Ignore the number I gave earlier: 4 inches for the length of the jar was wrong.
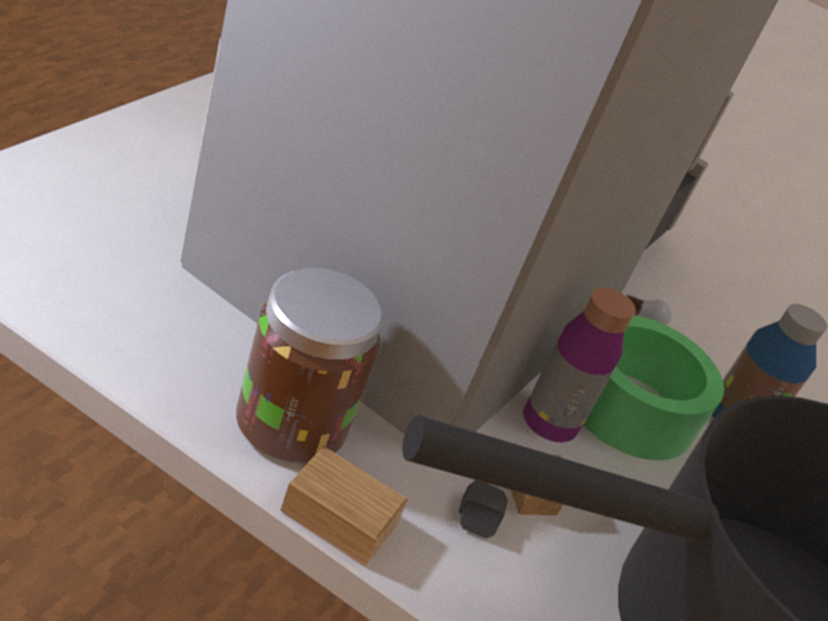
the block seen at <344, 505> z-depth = 21.9 inches
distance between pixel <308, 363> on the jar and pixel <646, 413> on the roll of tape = 10 inches
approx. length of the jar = 4.6 inches
